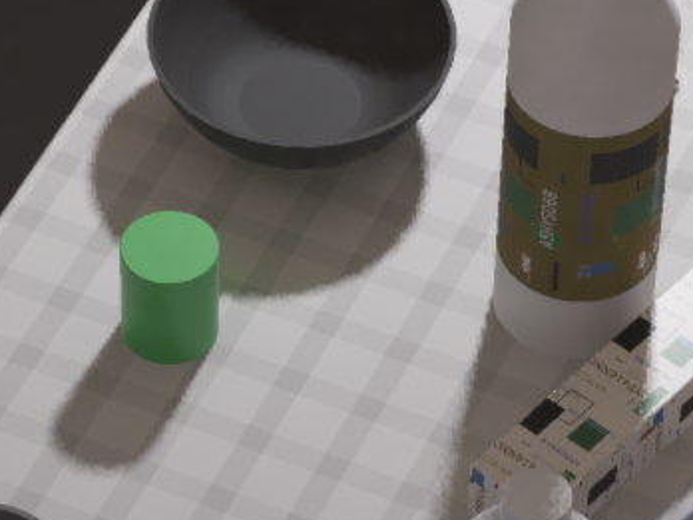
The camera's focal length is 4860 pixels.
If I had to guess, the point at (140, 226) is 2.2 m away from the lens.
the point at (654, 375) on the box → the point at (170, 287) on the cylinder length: 0.22 m
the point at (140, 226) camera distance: 2.25 m
